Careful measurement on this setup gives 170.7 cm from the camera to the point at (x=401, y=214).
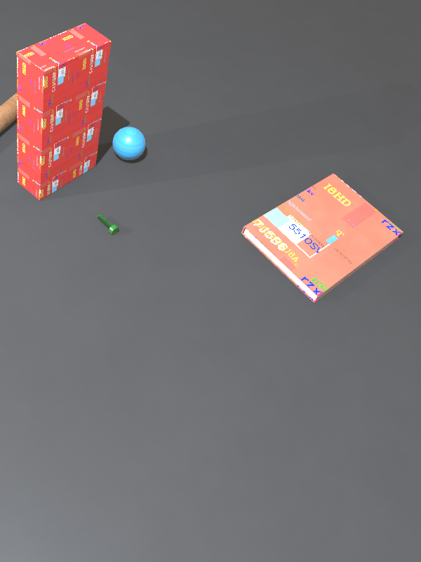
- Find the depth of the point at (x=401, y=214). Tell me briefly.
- It's 170.7 cm away.
